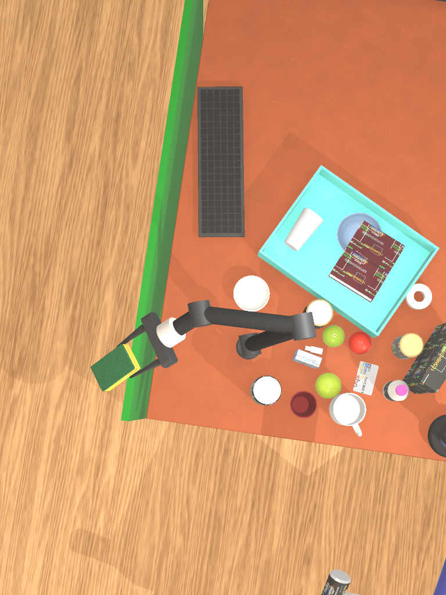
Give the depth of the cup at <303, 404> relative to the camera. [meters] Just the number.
2.84
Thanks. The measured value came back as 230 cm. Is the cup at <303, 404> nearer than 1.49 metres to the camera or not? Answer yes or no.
No
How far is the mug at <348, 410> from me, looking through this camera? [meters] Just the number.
2.3
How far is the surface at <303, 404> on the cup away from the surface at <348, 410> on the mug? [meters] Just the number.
0.1
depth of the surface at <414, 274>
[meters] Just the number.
2.34
